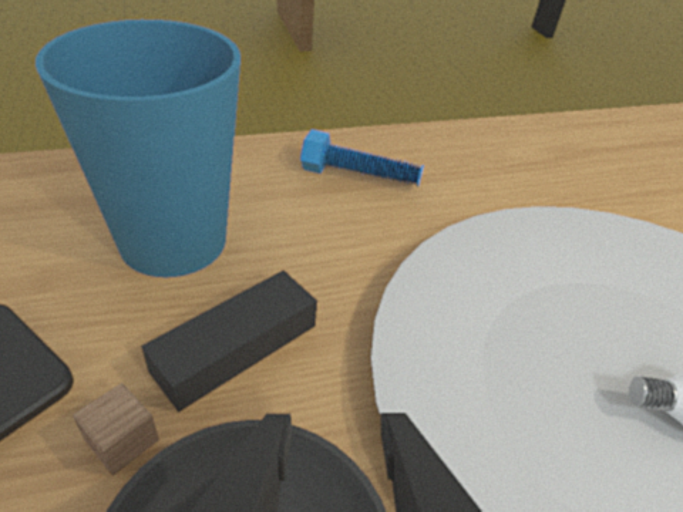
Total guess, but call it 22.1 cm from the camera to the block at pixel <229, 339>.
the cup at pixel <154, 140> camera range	22.4 cm.
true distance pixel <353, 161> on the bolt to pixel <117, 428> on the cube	22.8 cm.
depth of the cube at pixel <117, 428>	20.3 cm.
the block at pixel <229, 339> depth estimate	24 cm.
